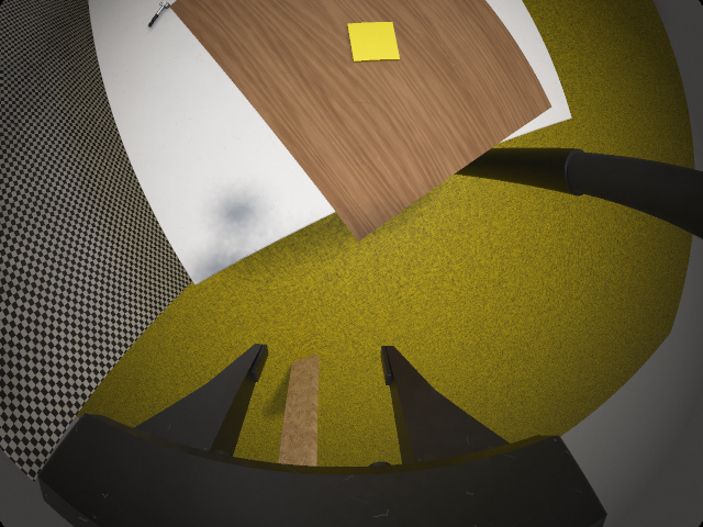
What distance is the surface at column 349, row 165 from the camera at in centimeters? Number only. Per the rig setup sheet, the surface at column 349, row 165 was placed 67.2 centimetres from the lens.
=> 67.2
